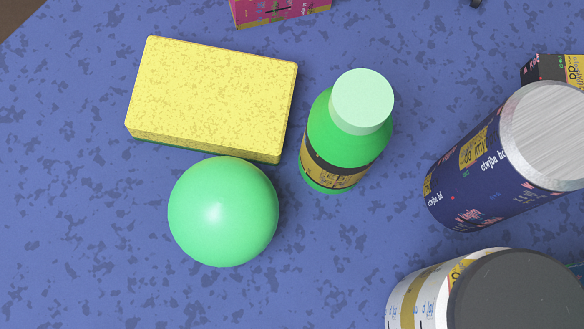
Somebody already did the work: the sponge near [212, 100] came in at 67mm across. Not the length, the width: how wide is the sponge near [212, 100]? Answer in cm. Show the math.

Real span: about 6.7 cm, as given
Answer: 6.7 cm
